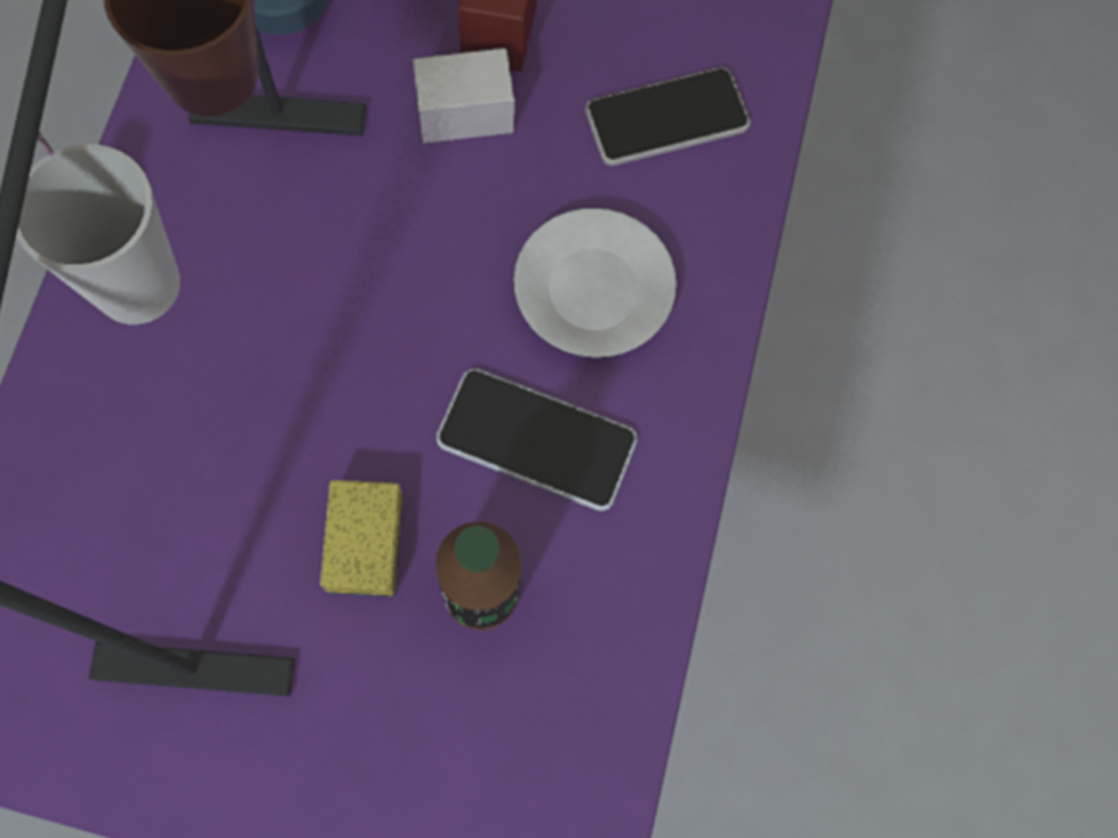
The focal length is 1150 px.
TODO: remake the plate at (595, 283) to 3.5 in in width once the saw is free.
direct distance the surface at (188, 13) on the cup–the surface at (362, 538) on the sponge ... 16 in
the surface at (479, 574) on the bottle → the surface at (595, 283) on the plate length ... 13.5 in
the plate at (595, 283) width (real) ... 5.4 in
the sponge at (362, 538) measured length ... 3.5 in
